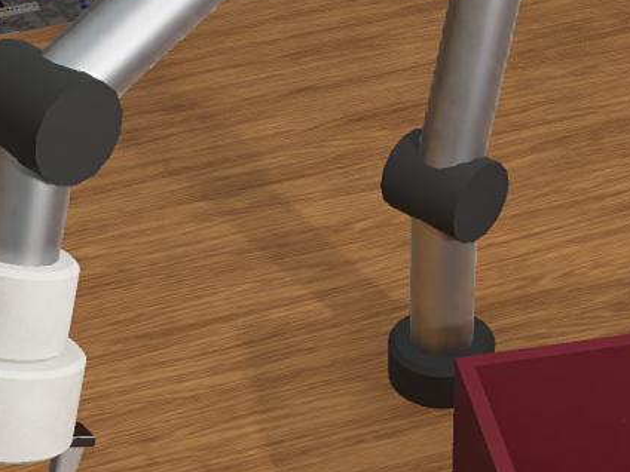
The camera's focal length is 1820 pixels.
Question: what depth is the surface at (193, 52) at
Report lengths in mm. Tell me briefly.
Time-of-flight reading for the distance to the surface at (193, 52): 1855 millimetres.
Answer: Using the given value, 1855 millimetres.

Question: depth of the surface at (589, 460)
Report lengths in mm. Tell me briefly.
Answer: The camera is 1311 millimetres from the surface at (589, 460).

